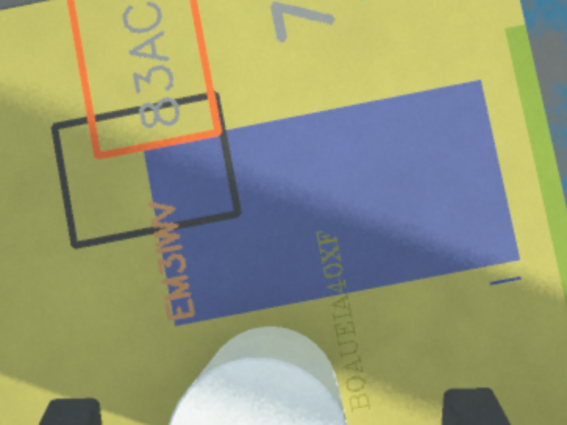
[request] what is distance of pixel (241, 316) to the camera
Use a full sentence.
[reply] The camera sees pixel (241, 316) at a depth of 9.8 inches.
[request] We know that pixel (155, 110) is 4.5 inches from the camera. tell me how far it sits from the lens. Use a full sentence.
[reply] The camera sees pixel (155, 110) at a depth of 4.5 inches.
